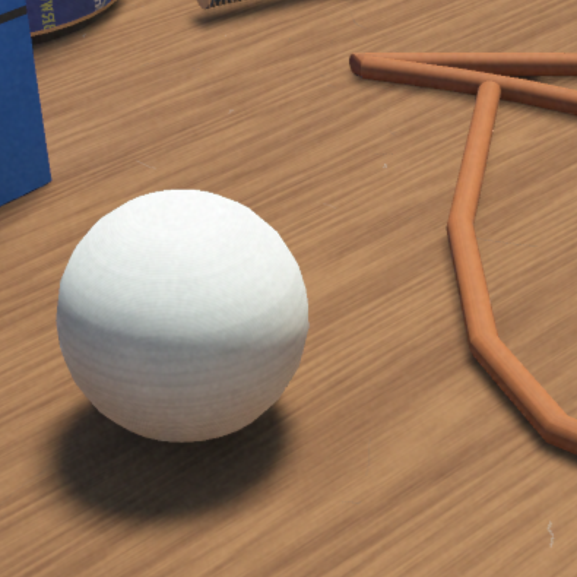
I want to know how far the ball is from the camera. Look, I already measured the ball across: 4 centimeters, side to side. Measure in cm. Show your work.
True size = 4.0 cm (as stated)
Edge pixels: (57, 316), (307, 316)
Apparent size = 307 - 57 = 250 px
Focal length ≈ 1480 px
Distance = focal length × true size / apparent size = 1480 × 4.0 / 250 = 23.7 cm
